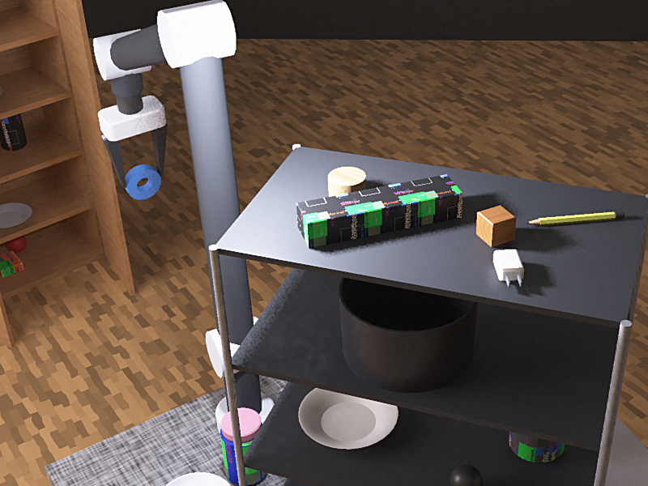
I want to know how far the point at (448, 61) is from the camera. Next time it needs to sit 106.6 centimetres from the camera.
440.7 centimetres
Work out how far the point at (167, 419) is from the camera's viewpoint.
166.9 centimetres
